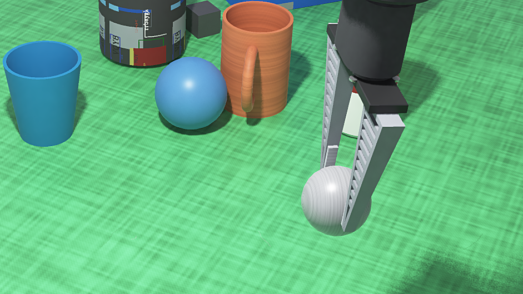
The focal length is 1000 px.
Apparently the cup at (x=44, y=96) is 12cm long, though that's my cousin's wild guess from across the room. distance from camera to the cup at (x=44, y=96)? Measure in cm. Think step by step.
Actual size ≈ 9.4 cm
Edge pixels: (37, 41), (62, 142)
Apparent size = √((62 − 37)² + (142 − 41)²) = 104 px
Distance = focal length × actual size / apparent size = 1000 × 9.4 / 104 = 90.4 cm
